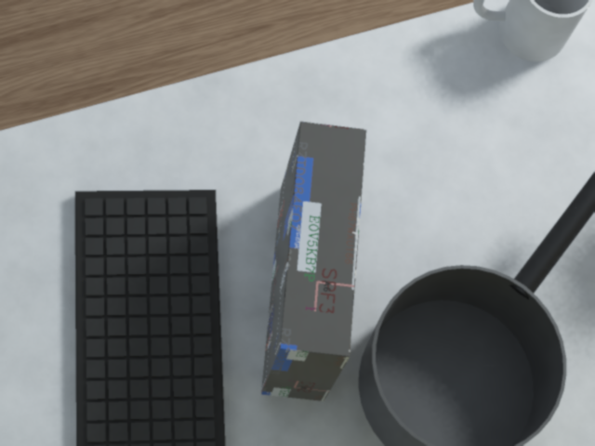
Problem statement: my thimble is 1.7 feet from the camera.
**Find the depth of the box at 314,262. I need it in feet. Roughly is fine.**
4 feet

